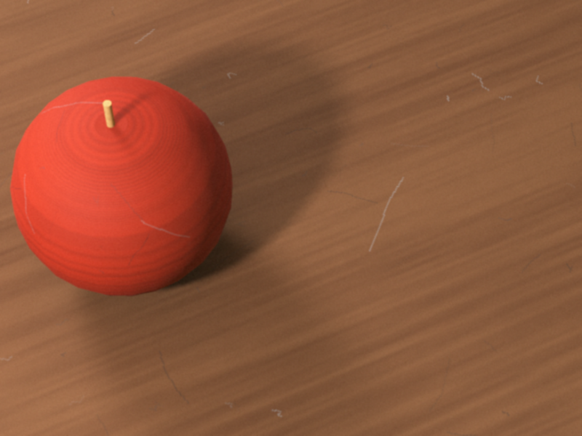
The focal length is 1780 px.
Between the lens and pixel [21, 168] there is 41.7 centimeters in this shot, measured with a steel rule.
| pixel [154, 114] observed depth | 41.3 centimeters |
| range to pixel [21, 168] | 41.7 centimeters |
